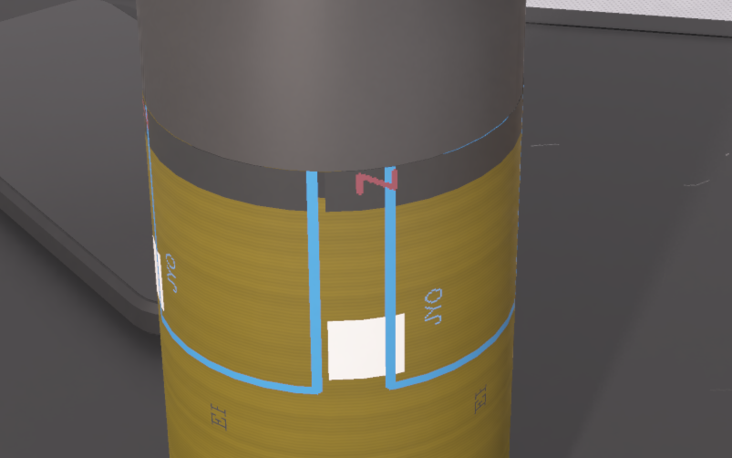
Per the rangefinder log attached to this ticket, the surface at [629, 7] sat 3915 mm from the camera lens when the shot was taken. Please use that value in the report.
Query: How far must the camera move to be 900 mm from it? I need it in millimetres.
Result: It works out to 3015 mm.
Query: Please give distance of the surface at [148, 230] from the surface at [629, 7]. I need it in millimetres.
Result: I get 3565 mm.
